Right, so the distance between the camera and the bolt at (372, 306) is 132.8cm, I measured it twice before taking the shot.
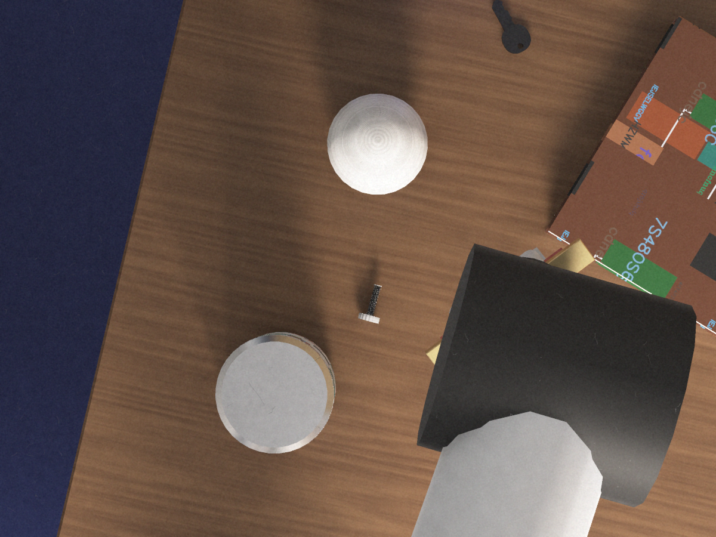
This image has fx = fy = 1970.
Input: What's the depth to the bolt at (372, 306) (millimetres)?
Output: 1328
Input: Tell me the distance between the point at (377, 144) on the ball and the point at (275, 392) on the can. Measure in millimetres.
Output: 176
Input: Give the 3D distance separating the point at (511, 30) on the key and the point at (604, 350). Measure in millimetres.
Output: 443
